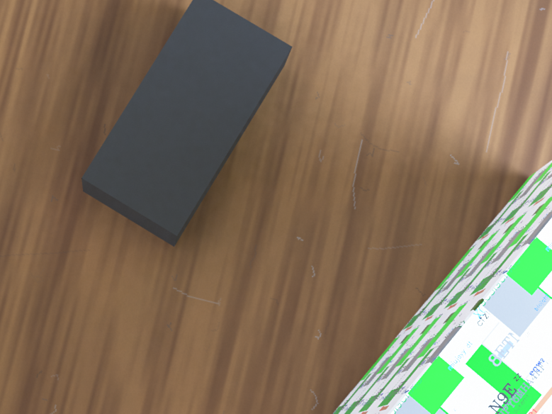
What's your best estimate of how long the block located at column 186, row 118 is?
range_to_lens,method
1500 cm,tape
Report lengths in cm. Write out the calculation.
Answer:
1500 cm can't be right, so I'll go by the picture.
Depth: about 82.2 cm
Endpoints: (125, 216), (245, 19)
Size in the image = sqrt((245 - 125)^2 + (216 - 19)^2) = 231 px
Focal length: about 1850 px
True size = depth * size in the image / focal length = 82.2 * 231 / 1850 = 10.3 cm
